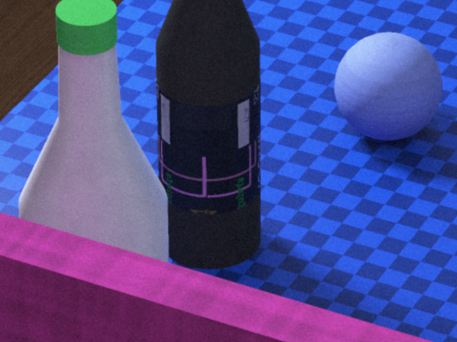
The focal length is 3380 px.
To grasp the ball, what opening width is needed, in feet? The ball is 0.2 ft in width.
0.2 ft
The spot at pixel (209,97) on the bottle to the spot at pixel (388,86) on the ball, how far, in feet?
0.5 ft
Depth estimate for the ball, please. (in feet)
6.2 ft
